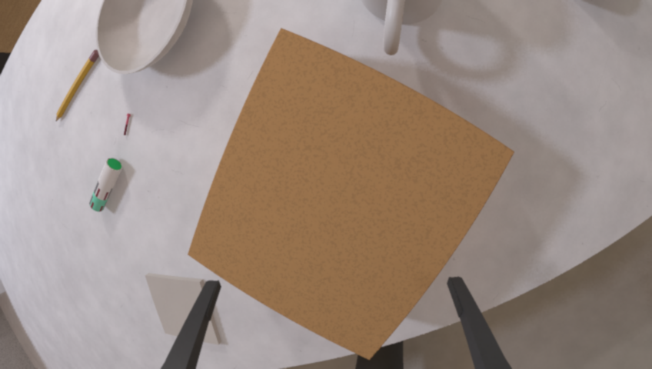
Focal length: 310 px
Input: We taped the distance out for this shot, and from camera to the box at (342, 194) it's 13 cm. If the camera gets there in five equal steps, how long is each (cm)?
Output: 2.6 cm
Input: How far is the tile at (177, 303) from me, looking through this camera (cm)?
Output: 22.5 cm
